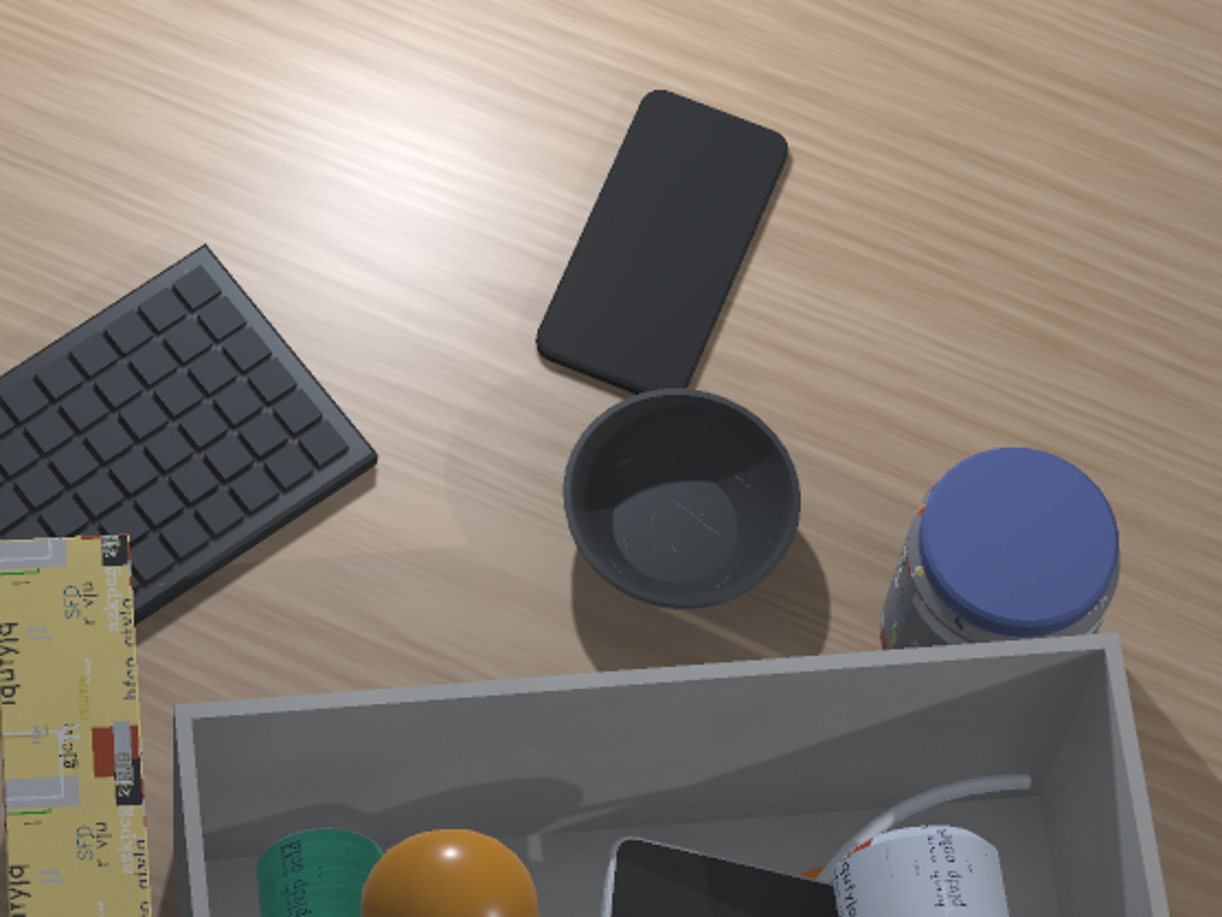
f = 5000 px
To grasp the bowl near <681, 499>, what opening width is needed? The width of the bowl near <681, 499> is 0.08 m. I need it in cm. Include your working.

Actual span ≈ 8.0 cm (given)
So the width is 8.0 cm.
